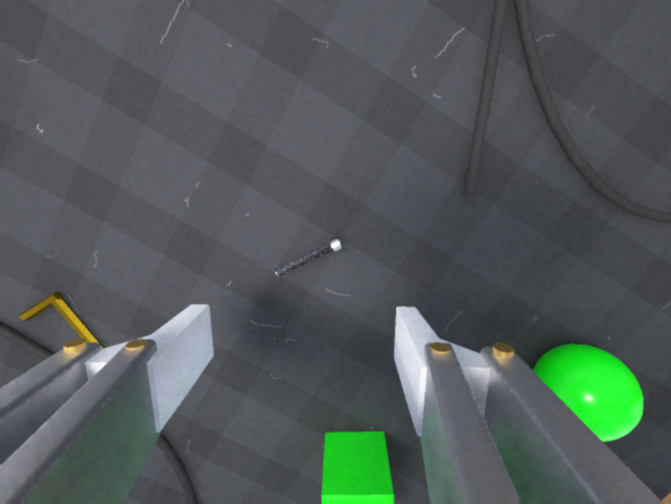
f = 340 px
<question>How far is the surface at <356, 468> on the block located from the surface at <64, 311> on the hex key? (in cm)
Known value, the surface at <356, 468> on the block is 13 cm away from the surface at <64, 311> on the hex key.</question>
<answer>13 cm</answer>
